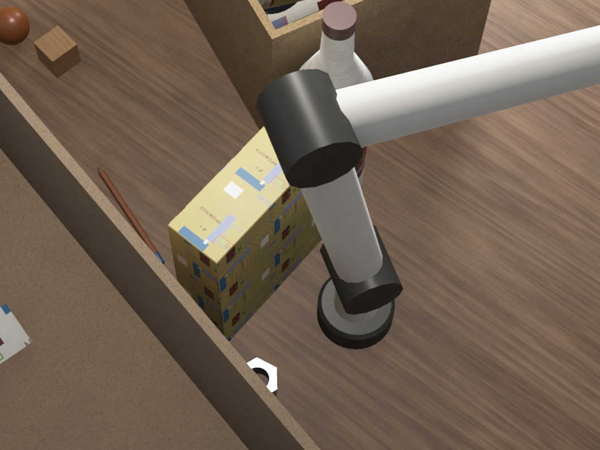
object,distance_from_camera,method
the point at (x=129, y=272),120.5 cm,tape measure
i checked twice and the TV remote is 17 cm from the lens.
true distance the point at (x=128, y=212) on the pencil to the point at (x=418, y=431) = 38.2 cm
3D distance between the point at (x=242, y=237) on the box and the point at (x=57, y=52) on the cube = 41 cm
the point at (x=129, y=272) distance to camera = 120.5 cm
